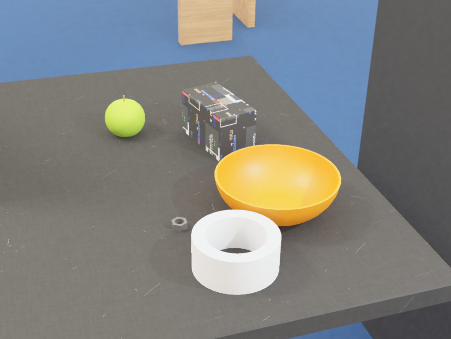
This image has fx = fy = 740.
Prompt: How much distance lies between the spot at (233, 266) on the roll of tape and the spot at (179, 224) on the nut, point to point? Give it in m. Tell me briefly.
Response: approx 0.149 m

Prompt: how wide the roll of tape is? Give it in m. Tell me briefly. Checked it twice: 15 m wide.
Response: Roughly 0.105 m. The 15 m figure must have the wrong number or unit.

